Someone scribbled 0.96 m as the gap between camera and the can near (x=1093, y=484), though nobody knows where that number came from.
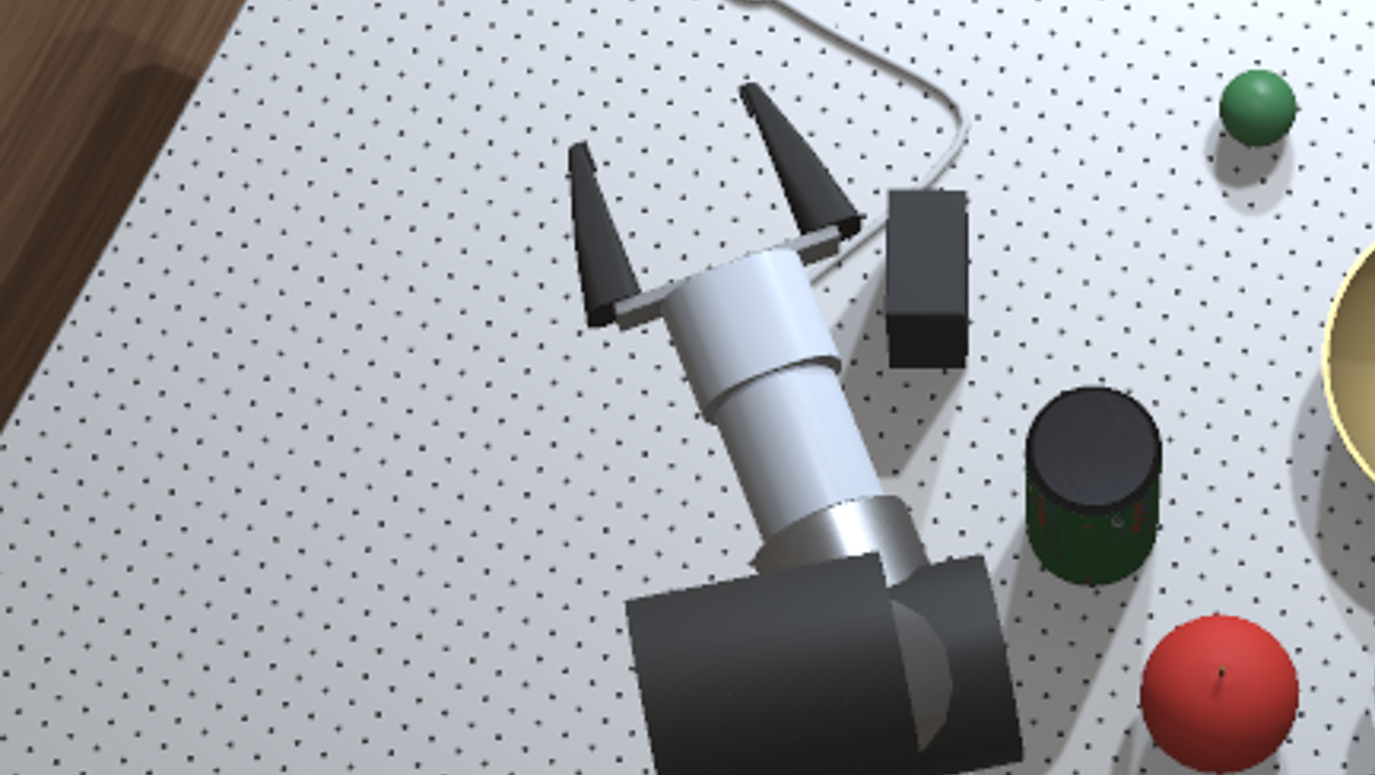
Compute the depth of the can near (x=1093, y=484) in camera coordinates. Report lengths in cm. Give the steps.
Real span ≈ 6.4 cm
Edges: (1027, 485), (1160, 485)
Span in the image = 1160 − 1027 = 133 px
Focal length ≈ 4870 px
Depth = focal length × real span ÷ span in the image = 4870 × 6.4 ÷ 133 = 234.3 cm
